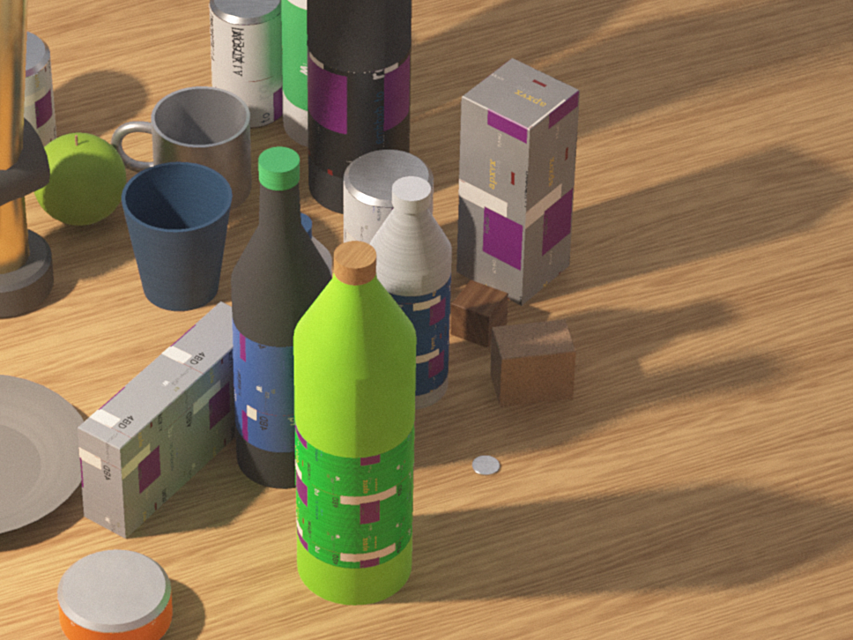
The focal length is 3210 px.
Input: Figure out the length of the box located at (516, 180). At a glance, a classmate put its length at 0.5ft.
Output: 0.7ft.
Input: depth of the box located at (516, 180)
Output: 8.5ft.
